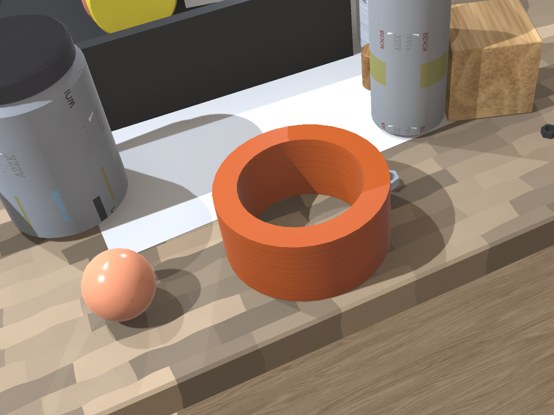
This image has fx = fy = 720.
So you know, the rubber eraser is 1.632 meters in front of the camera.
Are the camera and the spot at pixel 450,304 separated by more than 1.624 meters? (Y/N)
N
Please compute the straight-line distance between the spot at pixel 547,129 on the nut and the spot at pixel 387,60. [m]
0.127
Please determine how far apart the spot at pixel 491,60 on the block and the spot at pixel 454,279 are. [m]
0.154
